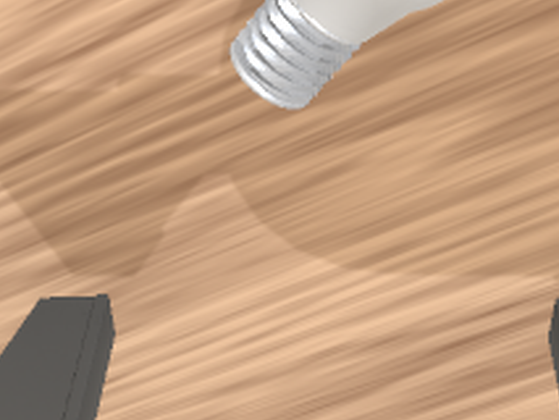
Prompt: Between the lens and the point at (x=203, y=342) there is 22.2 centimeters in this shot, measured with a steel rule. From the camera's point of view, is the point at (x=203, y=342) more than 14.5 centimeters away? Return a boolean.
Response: true

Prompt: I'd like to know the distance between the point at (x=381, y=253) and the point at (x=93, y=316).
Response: 5.6 centimeters

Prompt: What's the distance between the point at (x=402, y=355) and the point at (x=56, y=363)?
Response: 7.5 centimeters

